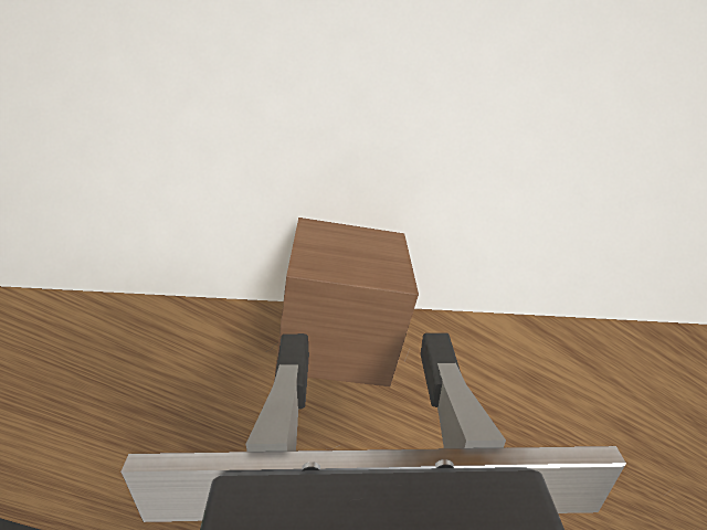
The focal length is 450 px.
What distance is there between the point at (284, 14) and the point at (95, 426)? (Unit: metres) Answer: About 0.271 m
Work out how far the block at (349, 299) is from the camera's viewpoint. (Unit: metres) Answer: About 0.176 m
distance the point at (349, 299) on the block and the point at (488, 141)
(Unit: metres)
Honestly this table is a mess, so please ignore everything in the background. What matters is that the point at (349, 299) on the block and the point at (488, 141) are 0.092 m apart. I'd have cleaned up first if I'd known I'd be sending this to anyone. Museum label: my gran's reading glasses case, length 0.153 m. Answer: 0.092 m
